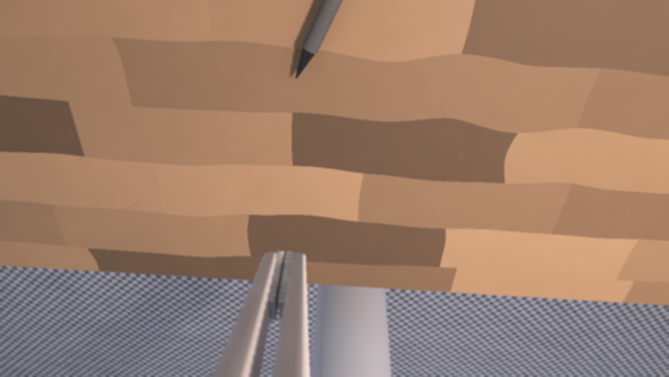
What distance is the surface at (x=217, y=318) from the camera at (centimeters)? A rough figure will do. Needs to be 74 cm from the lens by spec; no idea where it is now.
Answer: Close to 151 cm.
